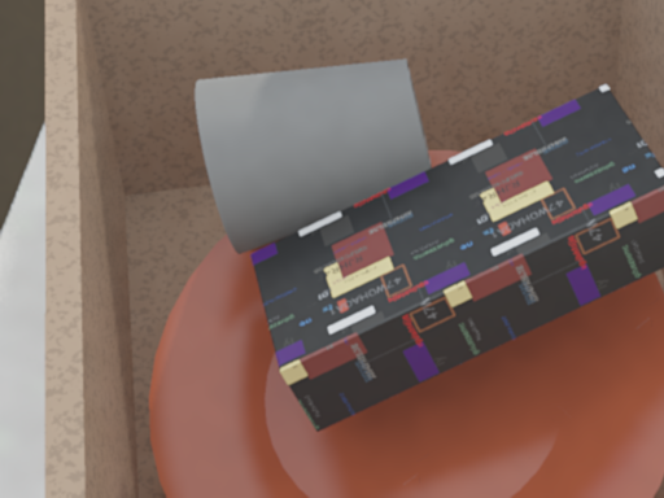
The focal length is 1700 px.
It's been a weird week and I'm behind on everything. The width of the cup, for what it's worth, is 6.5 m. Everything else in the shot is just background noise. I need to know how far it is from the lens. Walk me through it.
6.5 m can't be right, so I'll go by the picture.
True size ≈ 6.5 cm
Endpoints: (296, 70), (330, 214)
Size in pixels = √((330 - 296)² + (214 - 70)²) = 148 px
Depth = focal length · true size / size in pixels = 1700 · 6.5 / 148 = 74.7 cm
